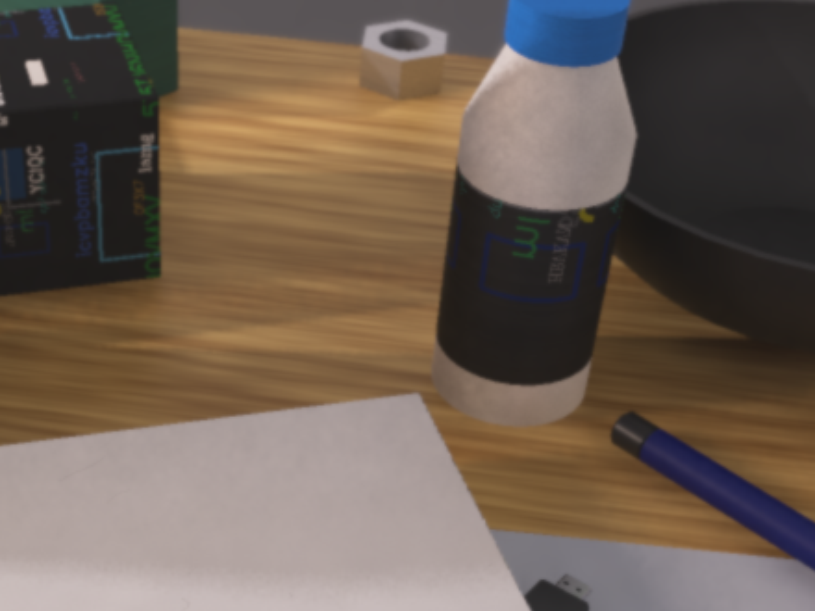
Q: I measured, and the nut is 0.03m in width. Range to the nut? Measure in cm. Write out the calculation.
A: True size ≈ 3.0 cm (as stated)
Opposite edges: (361, 56), (444, 63)
Size in pixels = √((444 - 361)² + (63 - 56)²) = 83 px
Focal length ≈ 1580 px
Depth = focal length · true size / size in pixels = 1580 · 3.0 / 83 = 57.1 cm
